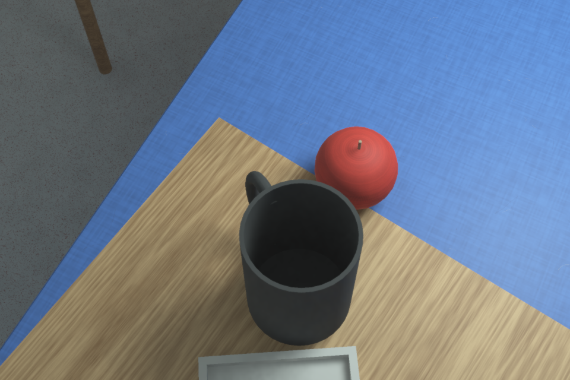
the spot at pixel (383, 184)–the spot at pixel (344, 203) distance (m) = 0.092
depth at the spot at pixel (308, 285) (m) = 0.621
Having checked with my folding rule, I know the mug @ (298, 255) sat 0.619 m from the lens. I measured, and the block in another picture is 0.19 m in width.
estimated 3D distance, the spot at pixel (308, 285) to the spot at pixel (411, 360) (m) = 0.095
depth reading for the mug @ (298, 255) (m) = 0.619
